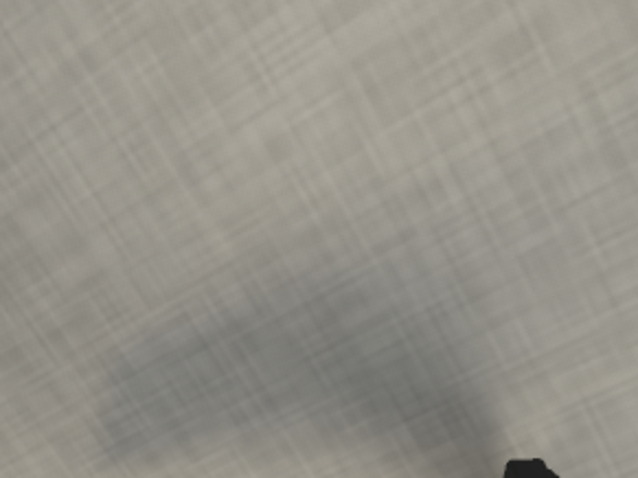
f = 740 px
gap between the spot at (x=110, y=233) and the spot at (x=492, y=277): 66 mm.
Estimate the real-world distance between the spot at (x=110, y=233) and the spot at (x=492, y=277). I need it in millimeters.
The distance from the spot at (x=110, y=233) to the spot at (x=492, y=277) is 66 mm.
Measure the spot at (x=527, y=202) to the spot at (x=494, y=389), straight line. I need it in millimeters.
The straight-line distance between the spot at (x=527, y=202) and the spot at (x=494, y=389) is 33 mm.
